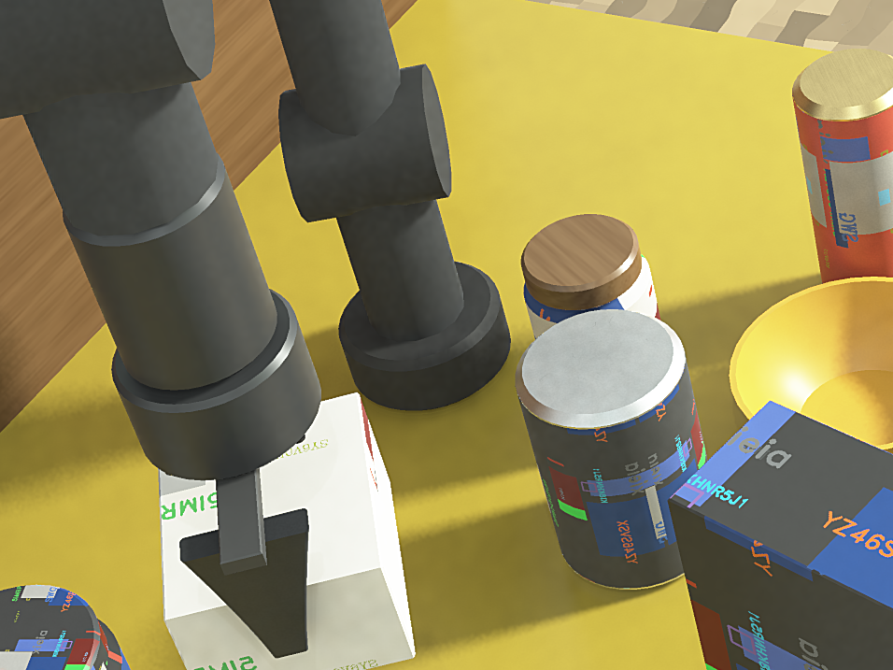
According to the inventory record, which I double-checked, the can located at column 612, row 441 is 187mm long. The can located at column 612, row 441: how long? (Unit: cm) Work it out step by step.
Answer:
True span: about 18.7 cm (from the question)
There's nothing to calculate: the length is 18.7 cm.
